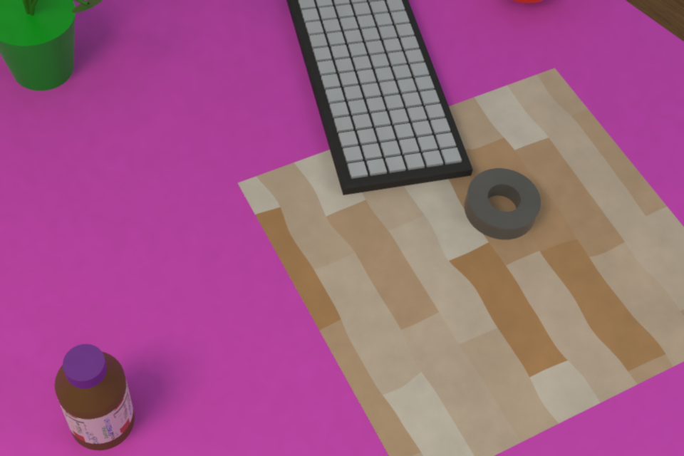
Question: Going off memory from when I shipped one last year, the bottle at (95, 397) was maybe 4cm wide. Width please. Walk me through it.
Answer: Distance ~ 75.0 cm
Endpoints: (61, 405), (128, 388)
Apparent size = sqrt((128 - 61)**2 + (405 - 388)**2) = 69 px
Focal length ~ 1000 px
True size = distance * apparent size / focal length = 75.0 * 69 / 1000 = 5.2 cm
